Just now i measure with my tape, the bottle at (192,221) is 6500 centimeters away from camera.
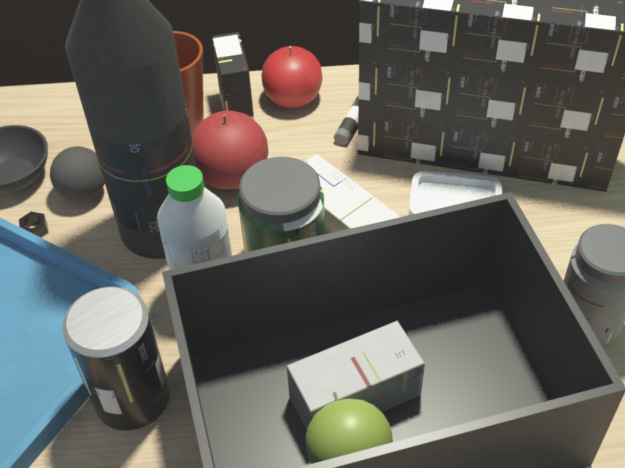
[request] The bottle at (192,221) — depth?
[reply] About 75.2 centimeters, going by the photo. Is 6500 centimeters a typo?
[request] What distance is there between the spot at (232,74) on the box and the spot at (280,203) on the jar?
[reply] 21.4 centimeters.
